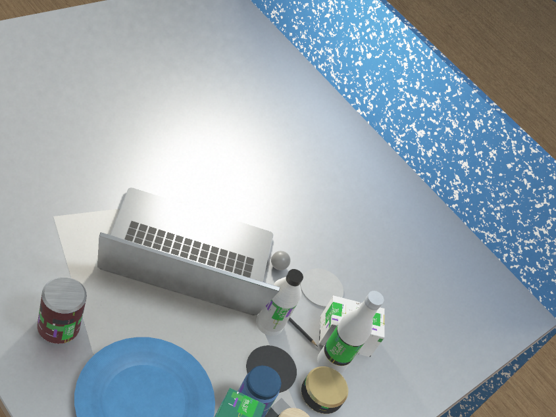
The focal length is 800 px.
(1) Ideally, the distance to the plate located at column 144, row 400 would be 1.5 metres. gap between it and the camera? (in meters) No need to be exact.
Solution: 1.4
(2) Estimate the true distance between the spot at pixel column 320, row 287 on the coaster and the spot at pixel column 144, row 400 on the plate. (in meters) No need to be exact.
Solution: 0.5
